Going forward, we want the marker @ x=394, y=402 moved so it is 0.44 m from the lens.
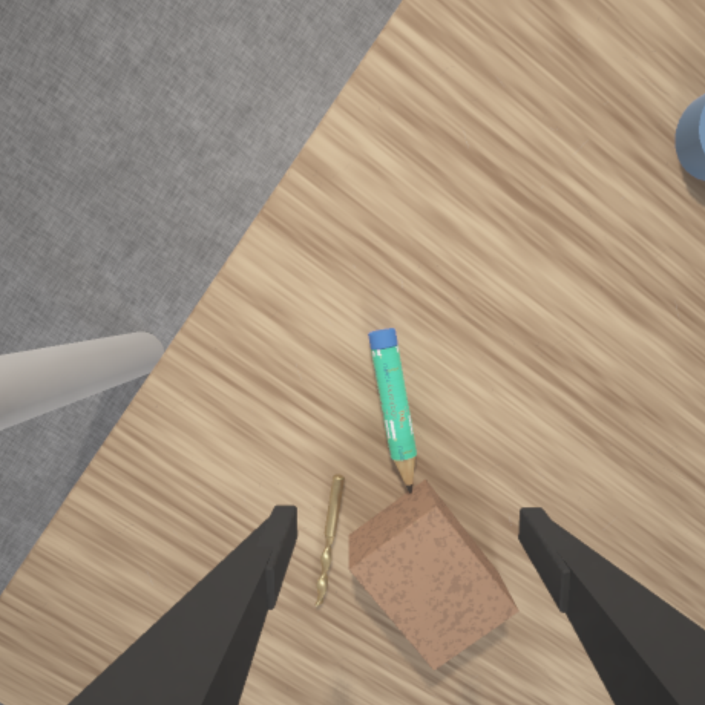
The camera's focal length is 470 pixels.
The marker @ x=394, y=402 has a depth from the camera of 0.308 m.
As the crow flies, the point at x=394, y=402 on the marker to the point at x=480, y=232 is 0.126 m.
